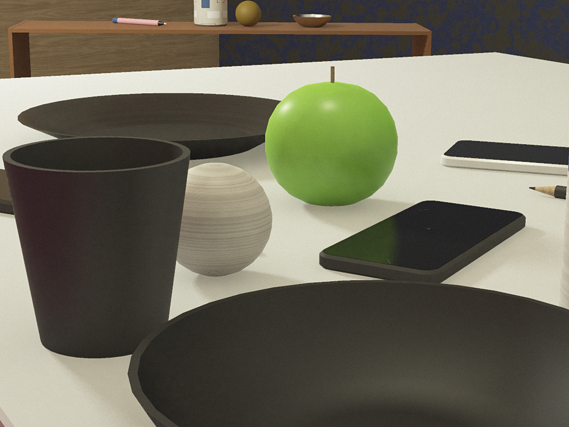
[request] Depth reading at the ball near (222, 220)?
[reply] 54.2 cm.
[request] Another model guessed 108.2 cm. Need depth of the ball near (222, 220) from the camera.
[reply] 54.2 cm.
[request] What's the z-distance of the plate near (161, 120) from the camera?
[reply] 98.7 cm.
